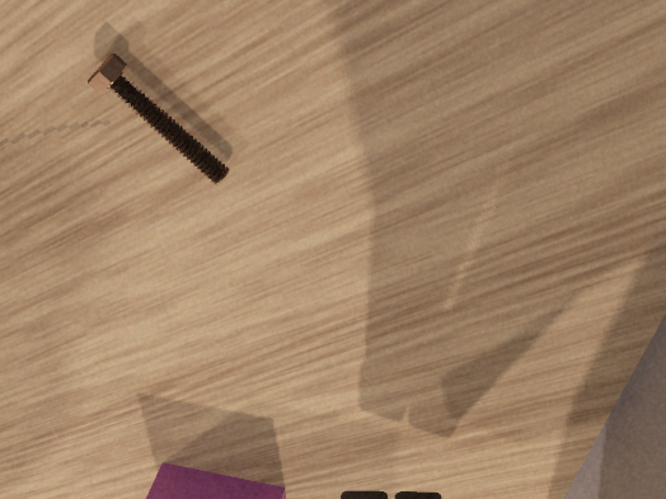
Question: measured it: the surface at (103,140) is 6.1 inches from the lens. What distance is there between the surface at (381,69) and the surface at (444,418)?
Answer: I get 3.2 inches.

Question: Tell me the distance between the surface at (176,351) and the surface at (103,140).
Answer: It comes to 2.1 inches.

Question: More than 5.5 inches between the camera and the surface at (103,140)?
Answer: yes

